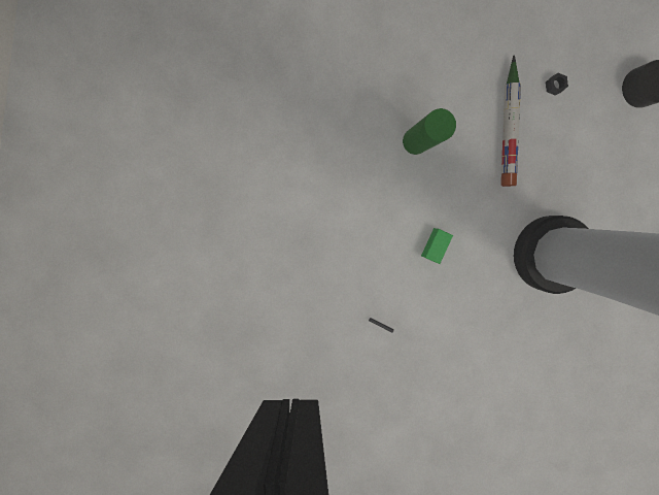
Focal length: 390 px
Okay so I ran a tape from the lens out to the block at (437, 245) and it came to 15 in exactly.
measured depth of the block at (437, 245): 15 in.
